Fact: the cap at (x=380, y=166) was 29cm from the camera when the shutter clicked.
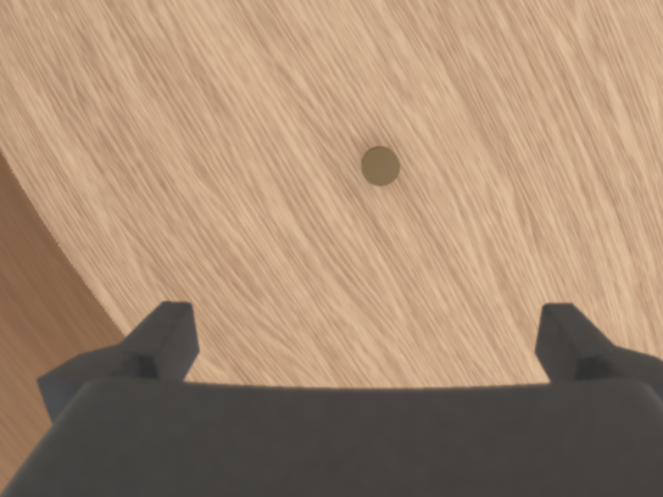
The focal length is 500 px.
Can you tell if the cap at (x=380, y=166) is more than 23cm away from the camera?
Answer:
yes
